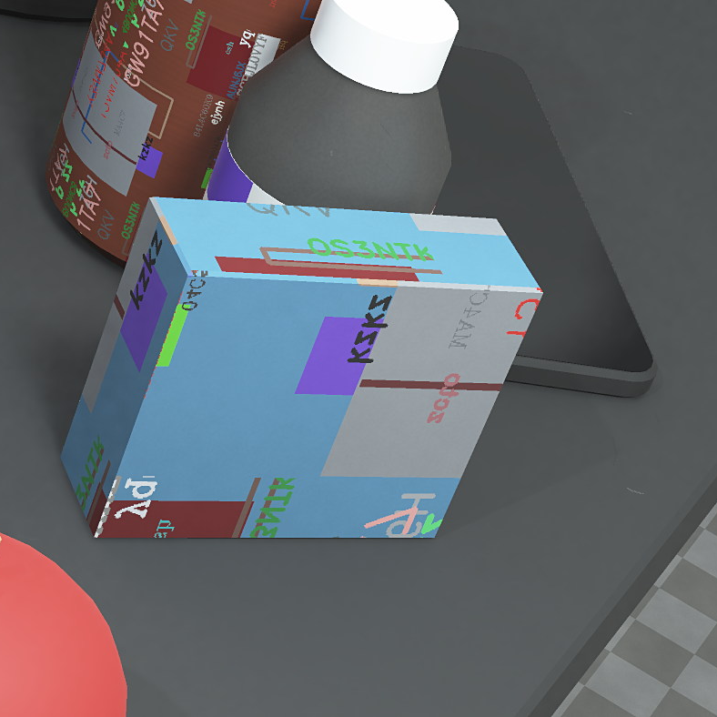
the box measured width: 0.089 m.
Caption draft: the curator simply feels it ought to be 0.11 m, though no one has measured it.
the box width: 0.089 m.
